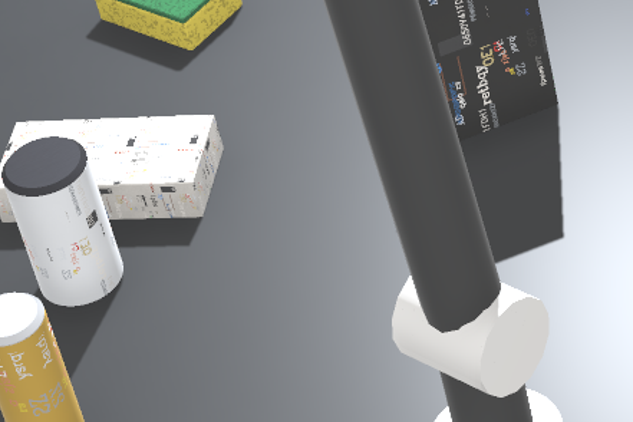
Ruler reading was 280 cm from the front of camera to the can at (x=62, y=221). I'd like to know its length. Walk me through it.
Depth = 280.0 cm (from the question)
Edges: (35, 139), (89, 303)
Size in pixels = sqrt((89 - 35)**2 + (303 - 139)**2) = 173 px
Focal length ~ 2960 px
True size = depth * size in pixels / focal length = 280.0 * 173 / 2960 = 16.4 cm
